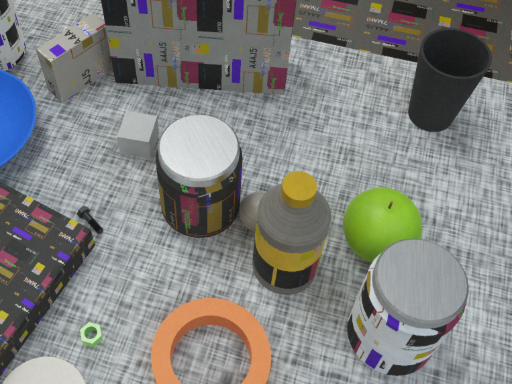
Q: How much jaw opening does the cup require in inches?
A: 2.7
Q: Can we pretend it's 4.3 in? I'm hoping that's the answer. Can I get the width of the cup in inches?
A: 2.7
